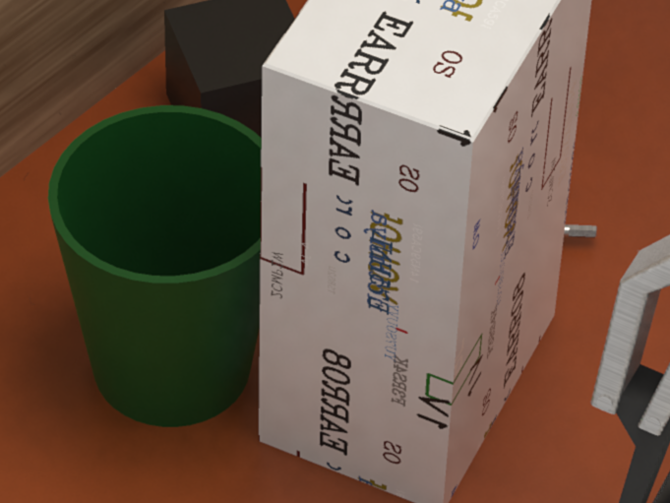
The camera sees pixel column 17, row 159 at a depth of 1.155 metres.
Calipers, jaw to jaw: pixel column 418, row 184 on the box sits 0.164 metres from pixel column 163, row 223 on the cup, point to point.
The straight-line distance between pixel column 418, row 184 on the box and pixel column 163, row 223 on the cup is 0.164 metres.
